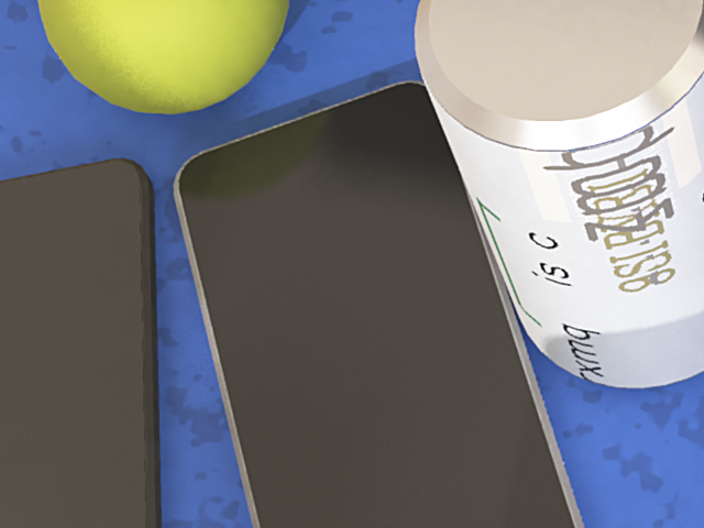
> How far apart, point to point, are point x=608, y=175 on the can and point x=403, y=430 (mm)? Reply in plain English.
118 mm or so.
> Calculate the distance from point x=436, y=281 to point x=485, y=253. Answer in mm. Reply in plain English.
About 15 mm, straight-line.
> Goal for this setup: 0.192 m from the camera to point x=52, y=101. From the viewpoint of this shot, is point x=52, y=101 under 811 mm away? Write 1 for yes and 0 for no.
1
